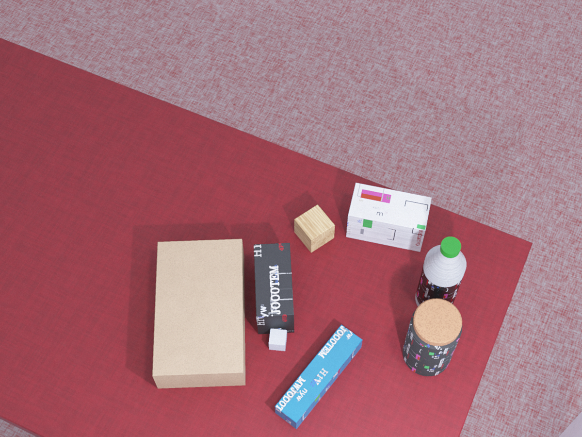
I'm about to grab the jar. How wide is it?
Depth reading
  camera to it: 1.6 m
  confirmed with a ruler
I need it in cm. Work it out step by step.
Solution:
Depth = 160.0 cm (your figure)
Endpoints: (408, 329), (456, 345)
Size in pixels = √((456 - 408)² + (345 - 329)²) = 51 px
Focal length ≈ 920 px
Actual size = depth · size in pixels / focal length = 160.0 · 51 / 920 = 8.9 cm
